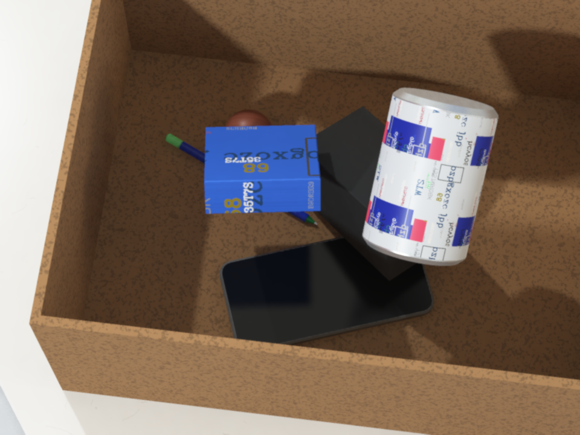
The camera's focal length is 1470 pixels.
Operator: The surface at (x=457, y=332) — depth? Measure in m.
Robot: approximately 1.135 m
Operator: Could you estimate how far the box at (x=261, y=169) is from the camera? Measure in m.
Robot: approximately 1.039 m
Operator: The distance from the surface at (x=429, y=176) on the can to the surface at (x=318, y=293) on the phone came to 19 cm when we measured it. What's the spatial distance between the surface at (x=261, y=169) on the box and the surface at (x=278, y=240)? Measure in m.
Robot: approximately 0.131 m
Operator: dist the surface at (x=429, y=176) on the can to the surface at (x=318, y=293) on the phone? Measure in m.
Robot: 0.19 m
